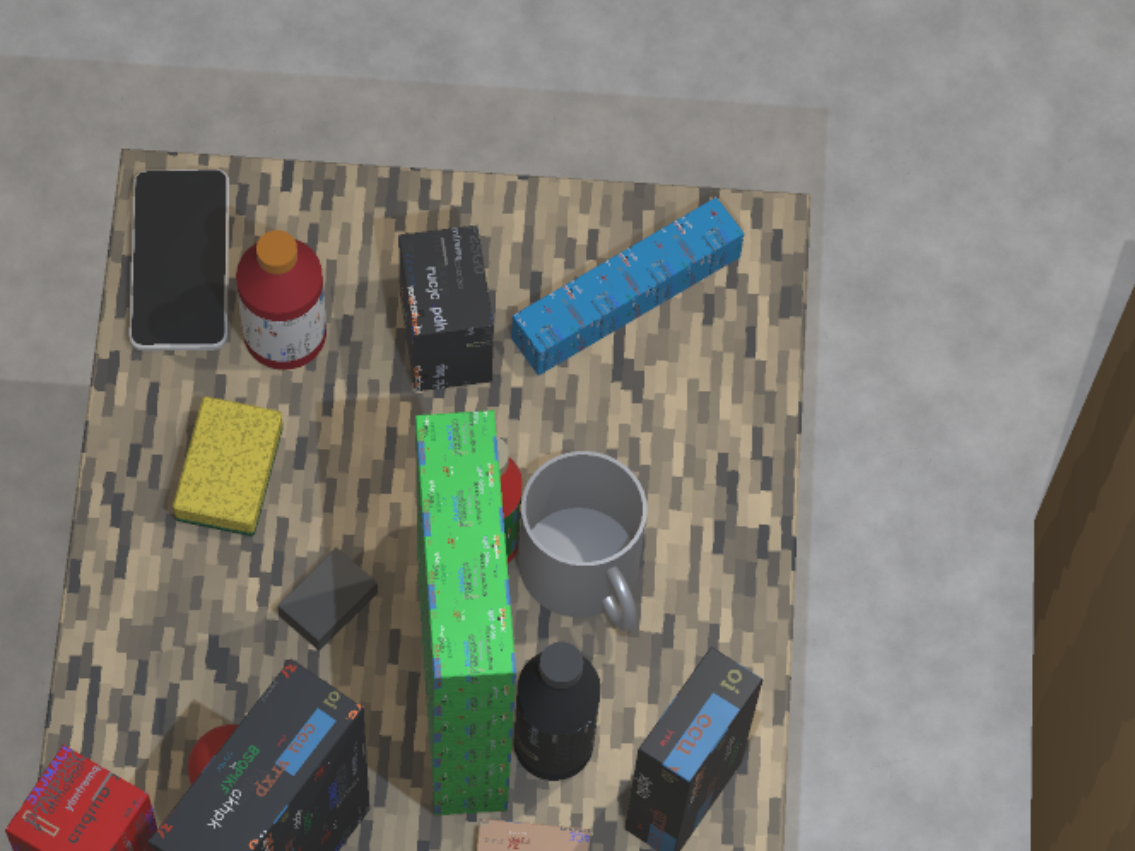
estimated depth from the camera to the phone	2.55 m
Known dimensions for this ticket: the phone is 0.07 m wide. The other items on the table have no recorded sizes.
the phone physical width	0.07 m
